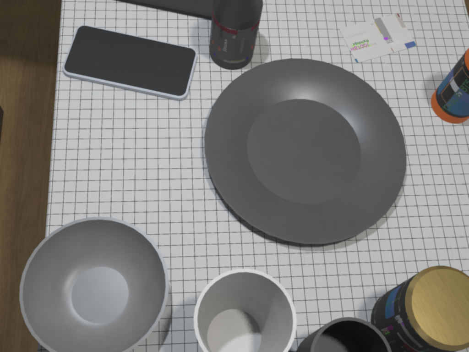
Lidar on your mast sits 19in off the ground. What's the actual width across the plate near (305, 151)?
~9.1in
